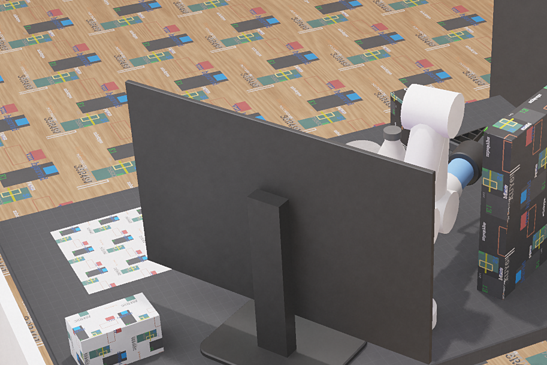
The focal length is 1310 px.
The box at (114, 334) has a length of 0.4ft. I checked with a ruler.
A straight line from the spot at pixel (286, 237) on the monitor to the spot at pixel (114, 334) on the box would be 0.9ft long.
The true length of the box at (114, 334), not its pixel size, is 0.4ft.
